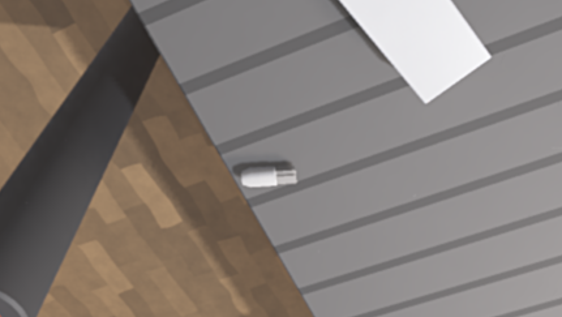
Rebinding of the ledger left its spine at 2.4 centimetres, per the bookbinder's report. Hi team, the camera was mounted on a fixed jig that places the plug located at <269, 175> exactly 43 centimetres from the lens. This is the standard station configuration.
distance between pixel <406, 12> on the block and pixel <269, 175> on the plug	16.2 centimetres
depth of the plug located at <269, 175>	43 centimetres
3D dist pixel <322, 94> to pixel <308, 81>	1.5 centimetres
